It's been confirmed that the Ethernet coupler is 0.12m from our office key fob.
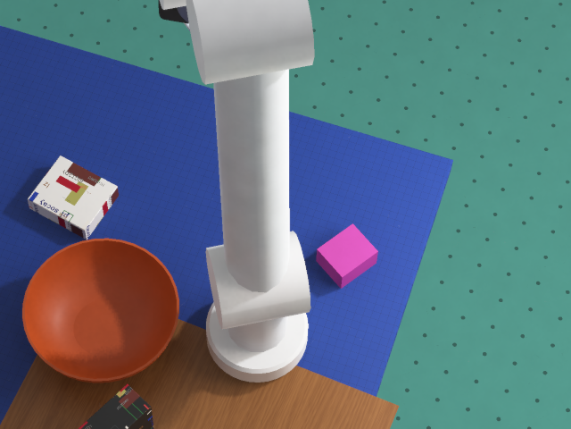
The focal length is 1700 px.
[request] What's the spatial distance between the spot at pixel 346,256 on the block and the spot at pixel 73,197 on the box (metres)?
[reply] around 0.35m
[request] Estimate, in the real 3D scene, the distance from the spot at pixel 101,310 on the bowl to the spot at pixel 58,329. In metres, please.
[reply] around 0.06m
